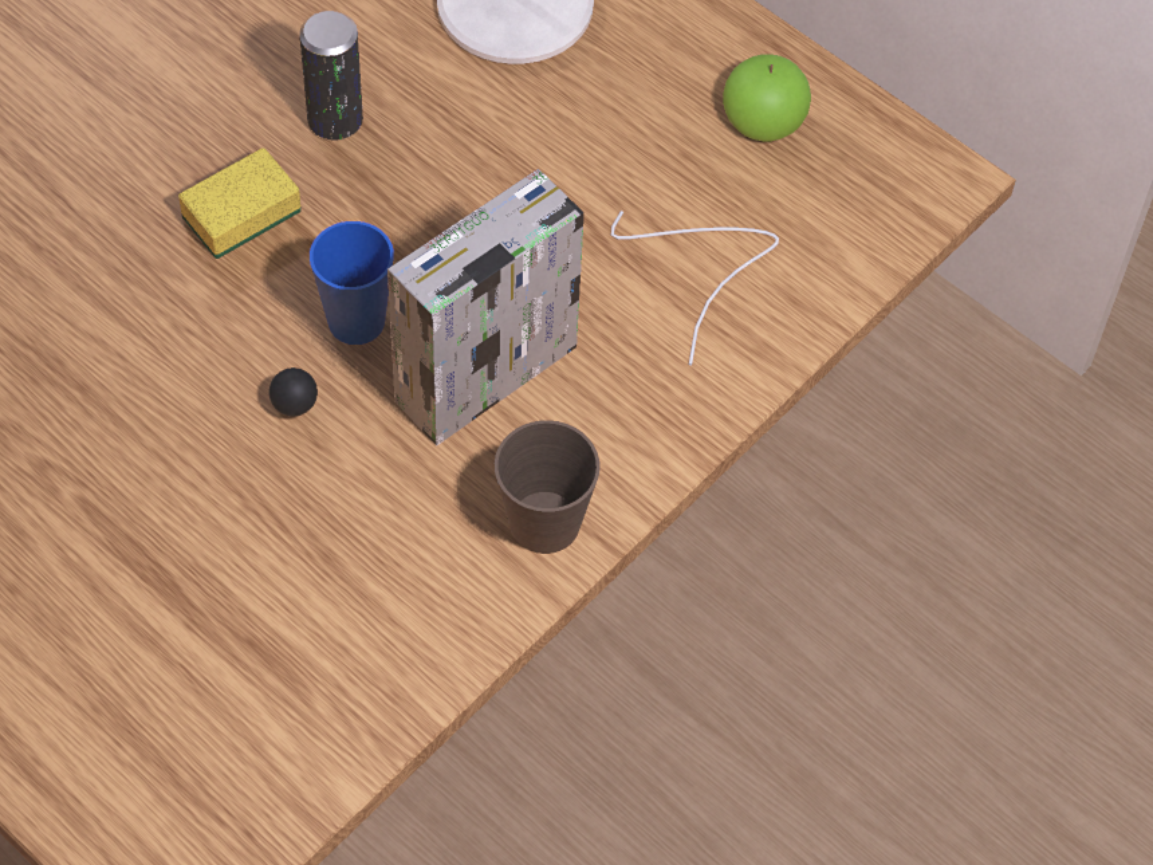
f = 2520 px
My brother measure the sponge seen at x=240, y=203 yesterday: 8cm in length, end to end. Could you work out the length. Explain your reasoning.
Actual size = 8.0 cm (from the question)
There's nothing to calculate: the length is 8.0 cm.
